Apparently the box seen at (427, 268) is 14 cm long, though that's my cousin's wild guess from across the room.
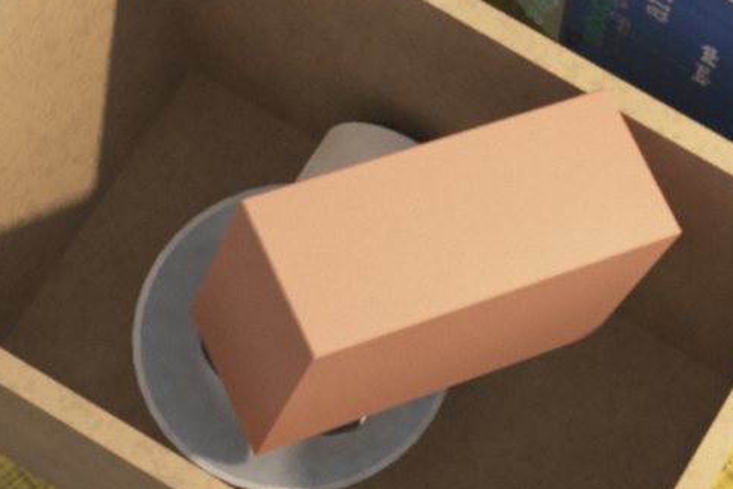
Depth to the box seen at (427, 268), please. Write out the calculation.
True span: about 16.7 cm
Opposite edges: (205, 343), (654, 181)
Span in the image = sqrt((654 - 205)^2 + (343 - 181)^2) = 477 px
Focal length: about 2210 px
Depth = focal length * true span / span in the image = 2210 * 16.7 / 477 = 77.4 cm
